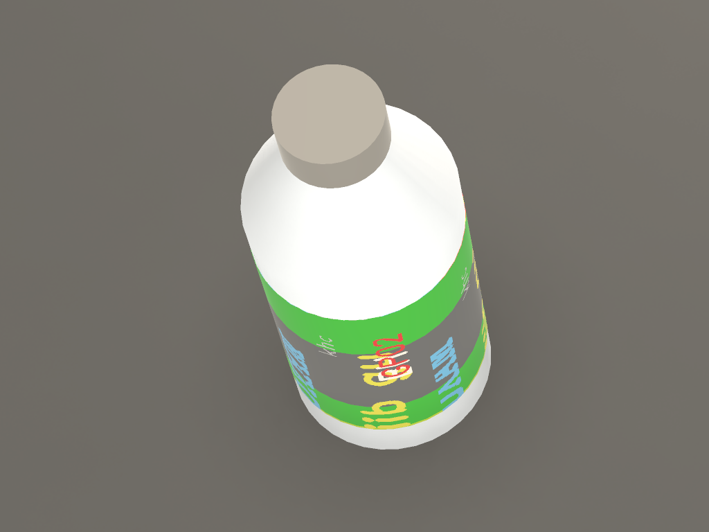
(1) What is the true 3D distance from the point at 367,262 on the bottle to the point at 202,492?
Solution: 129 millimeters.
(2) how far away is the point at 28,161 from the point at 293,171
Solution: 196 millimeters.
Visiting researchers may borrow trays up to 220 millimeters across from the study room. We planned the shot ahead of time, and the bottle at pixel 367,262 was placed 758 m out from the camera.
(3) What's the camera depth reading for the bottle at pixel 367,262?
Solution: That 758 m doesn't fit this picture. I'd estimate 758 millimeters.
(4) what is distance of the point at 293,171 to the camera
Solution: 743 millimeters.
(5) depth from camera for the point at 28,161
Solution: 917 millimeters.
